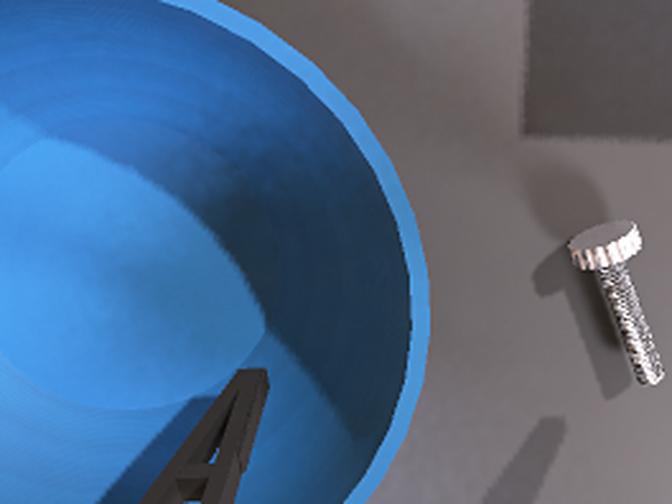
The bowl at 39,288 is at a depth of 17.2 centimetres.
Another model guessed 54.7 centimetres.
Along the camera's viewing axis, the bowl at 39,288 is 17.2 centimetres out.
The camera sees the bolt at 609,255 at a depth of 16 centimetres.
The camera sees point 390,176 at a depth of 13.2 centimetres.
